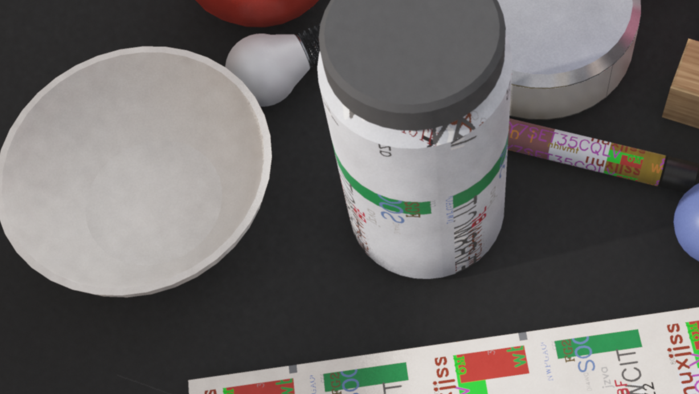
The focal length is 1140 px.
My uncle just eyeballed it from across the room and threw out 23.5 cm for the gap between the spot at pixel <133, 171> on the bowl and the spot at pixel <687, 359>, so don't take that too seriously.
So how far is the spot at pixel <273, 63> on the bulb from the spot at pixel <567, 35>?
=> About 12.6 cm.
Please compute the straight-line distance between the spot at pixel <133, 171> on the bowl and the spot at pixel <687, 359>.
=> It's about 24.8 cm.
